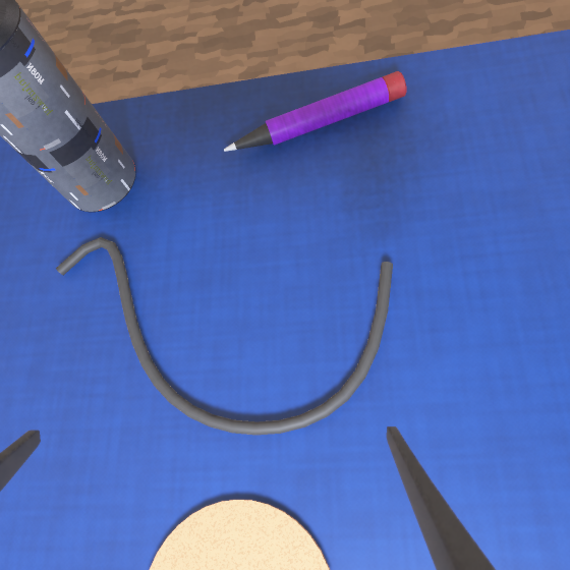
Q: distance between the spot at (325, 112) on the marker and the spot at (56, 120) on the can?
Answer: 16.4cm.
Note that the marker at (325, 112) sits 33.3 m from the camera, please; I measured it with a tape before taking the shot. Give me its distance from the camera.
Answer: About 33.3cm, going by the photo. Is 33.3 m a typo?
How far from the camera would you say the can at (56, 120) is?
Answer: 27.8cm.
